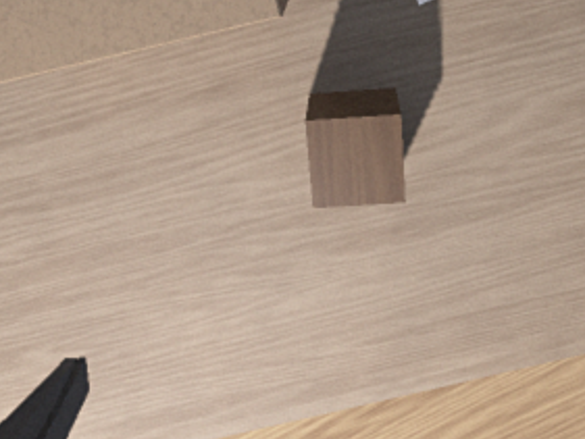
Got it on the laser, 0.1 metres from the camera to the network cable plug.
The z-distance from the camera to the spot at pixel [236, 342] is 0.38 metres.
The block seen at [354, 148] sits 0.3 metres from the camera.
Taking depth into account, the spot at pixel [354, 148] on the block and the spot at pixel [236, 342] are 0.12 metres apart.
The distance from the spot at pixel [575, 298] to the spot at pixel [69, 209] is 0.21 metres.
